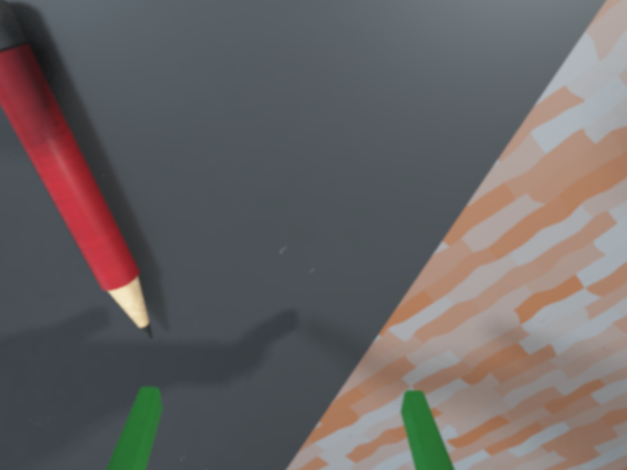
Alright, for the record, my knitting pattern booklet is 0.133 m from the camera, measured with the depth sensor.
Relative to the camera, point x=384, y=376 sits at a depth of 0.239 m.
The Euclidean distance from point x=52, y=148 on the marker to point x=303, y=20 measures 0.093 m.
